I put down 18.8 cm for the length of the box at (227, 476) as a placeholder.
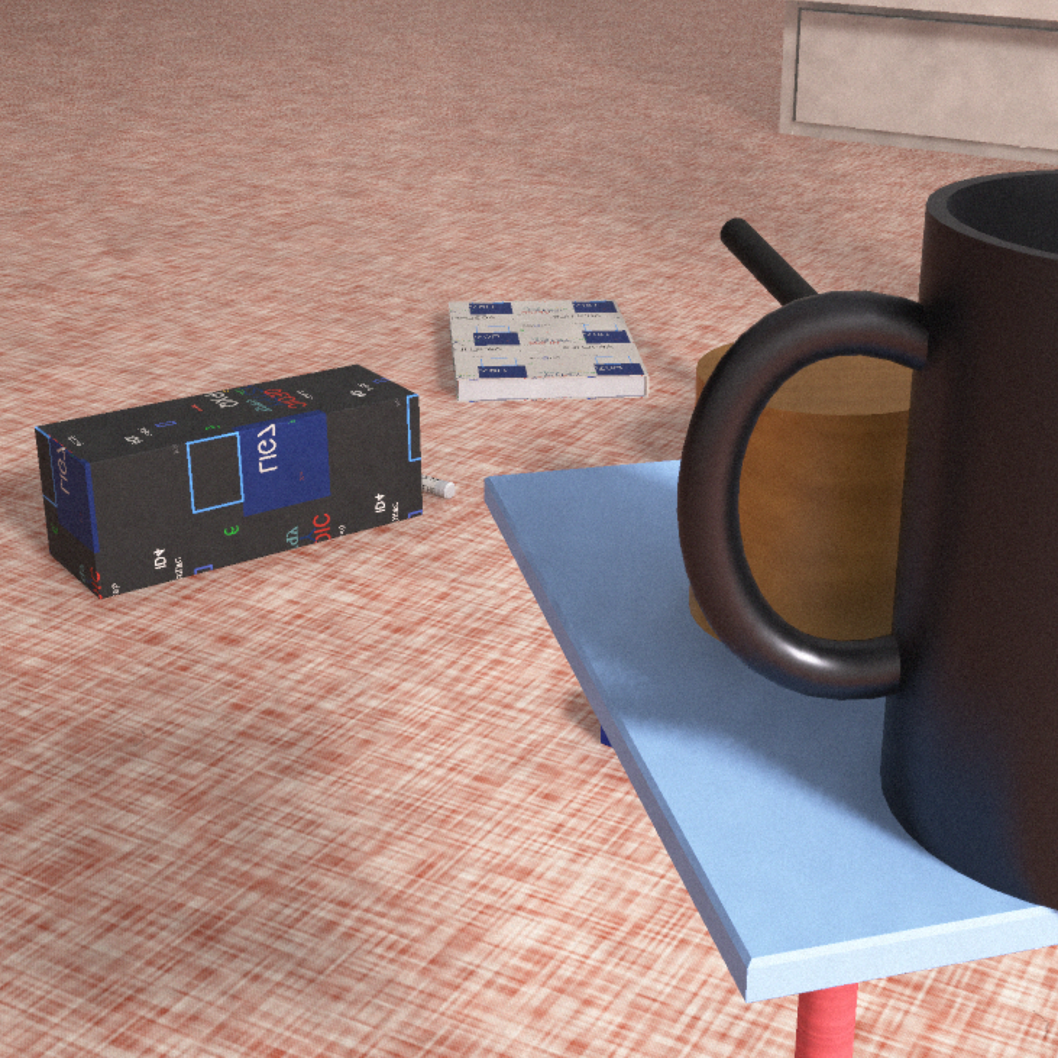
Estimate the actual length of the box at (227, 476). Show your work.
Depth ≈ 90.8 cm
Edge pixels: (45, 517), (420, 444)
Size in pixels = sqrt((420 - 45)^2 + (517 - 444)^2) = 382 px
Focal length ≈ 1680 px
Actual size = depth * size in pixels / focal length = 90.8 * 382 / 1680 = 20.6 cm
